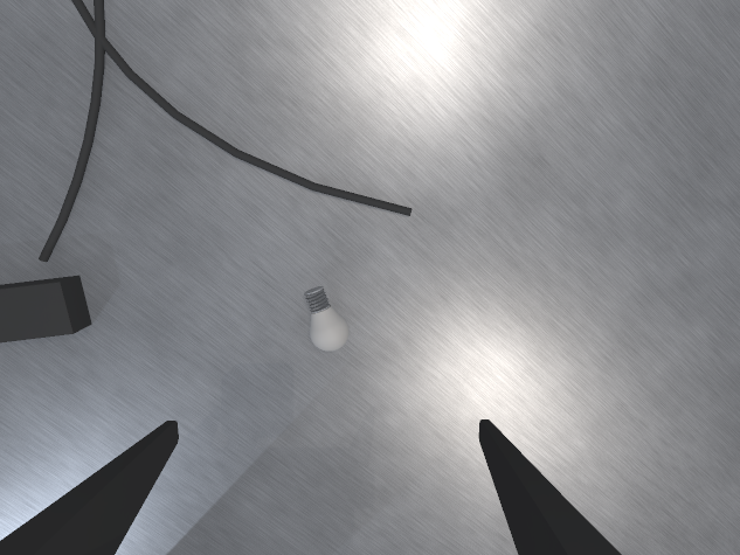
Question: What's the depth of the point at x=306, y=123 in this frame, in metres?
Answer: 0.242 m

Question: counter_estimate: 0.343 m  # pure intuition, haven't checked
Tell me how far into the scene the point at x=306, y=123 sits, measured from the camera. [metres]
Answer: 0.242 m

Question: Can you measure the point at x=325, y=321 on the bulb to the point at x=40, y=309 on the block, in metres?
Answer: 0.152 m

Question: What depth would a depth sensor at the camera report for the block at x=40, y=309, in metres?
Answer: 0.237 m

